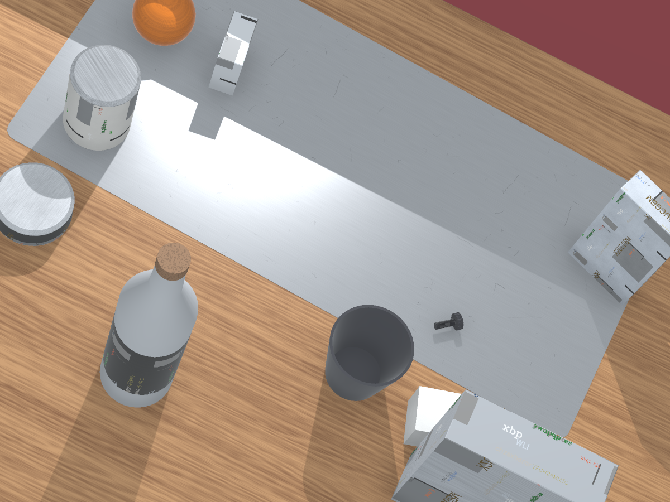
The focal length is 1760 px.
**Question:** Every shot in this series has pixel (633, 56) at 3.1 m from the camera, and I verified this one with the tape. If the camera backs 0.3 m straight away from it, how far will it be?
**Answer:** That would be 3.4 m.

